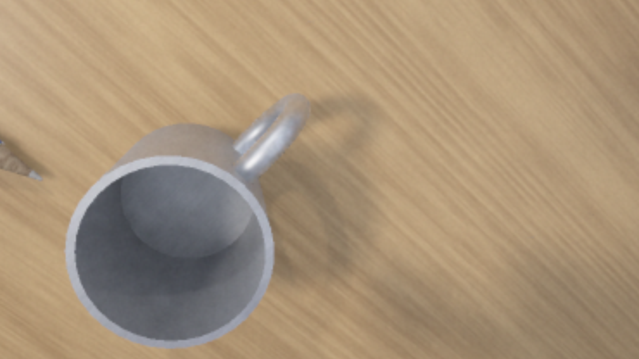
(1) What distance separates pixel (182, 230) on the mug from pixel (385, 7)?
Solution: approx. 0.144 m
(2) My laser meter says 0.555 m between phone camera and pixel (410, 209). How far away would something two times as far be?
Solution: 1.11 m
